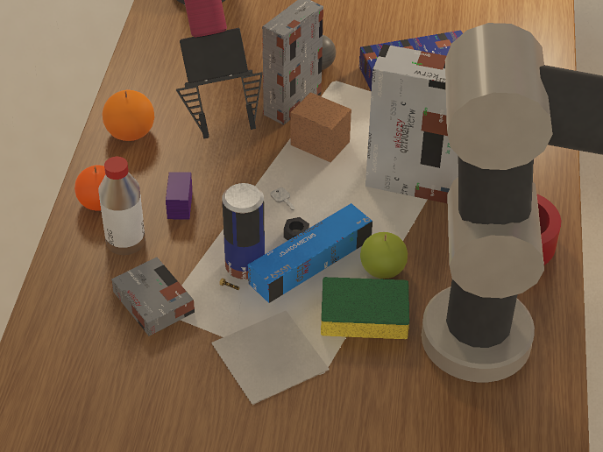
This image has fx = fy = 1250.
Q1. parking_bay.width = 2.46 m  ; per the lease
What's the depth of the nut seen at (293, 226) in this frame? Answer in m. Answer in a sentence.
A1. That's 1.72 m.

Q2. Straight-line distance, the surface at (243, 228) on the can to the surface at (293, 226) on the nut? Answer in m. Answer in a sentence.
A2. That's roughly 0.15 m.

